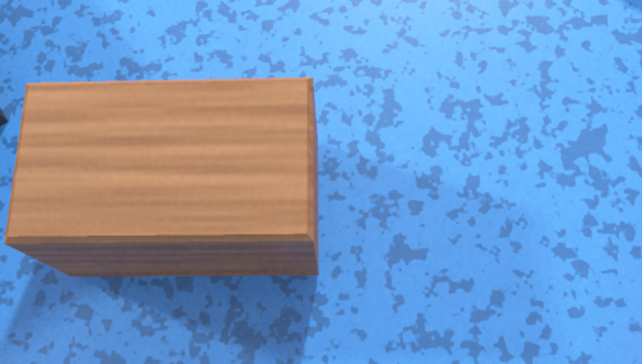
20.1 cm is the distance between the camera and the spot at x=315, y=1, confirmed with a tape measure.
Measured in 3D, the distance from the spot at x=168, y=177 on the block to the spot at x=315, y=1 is 8.1 cm.
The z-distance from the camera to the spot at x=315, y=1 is 20.1 cm.
